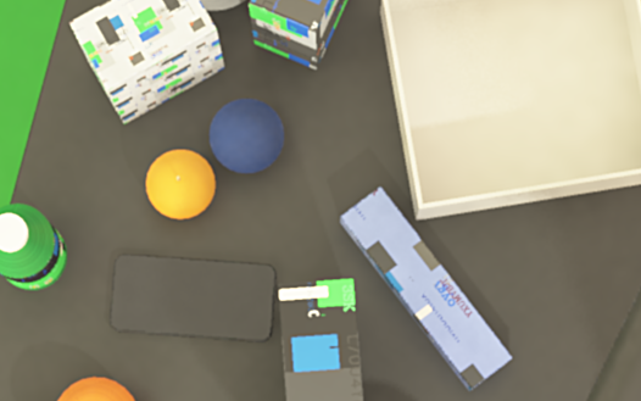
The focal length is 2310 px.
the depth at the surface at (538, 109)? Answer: 6.9 feet.
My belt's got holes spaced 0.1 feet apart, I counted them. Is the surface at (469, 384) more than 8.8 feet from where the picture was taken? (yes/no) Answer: No.
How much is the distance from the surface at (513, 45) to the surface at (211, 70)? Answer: 0.9 feet.
